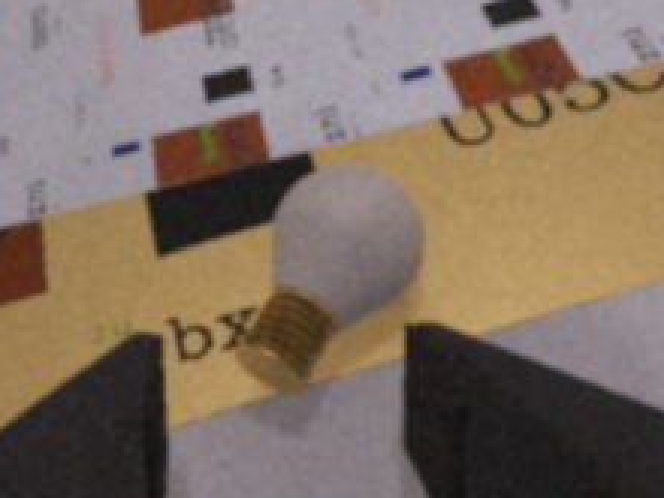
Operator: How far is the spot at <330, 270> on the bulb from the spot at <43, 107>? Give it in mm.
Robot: Around 97 mm
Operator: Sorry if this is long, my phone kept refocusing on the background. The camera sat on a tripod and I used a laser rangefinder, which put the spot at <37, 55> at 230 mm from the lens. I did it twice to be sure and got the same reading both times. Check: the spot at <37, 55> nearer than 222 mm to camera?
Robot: No
